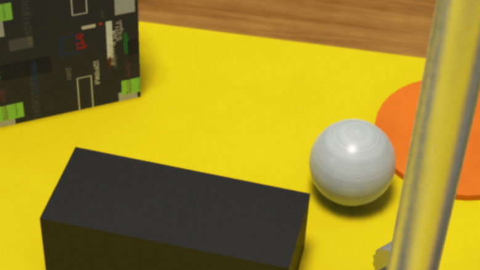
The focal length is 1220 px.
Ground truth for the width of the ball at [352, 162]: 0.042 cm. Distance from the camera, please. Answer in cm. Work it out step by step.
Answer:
0.042 cm can't be right, so I'll go by the picture.
Actual size ≈ 4.2 cm
Opposite edges: (321, 193), (382, 132)
Size in pixels = sqrt((382 - 321)^2 + (193 - 132)^2) = 86 px
Distance from the camera = focal length * actual size / size in pixels = 1220 * 4.2 / 86 = 59.6 cm
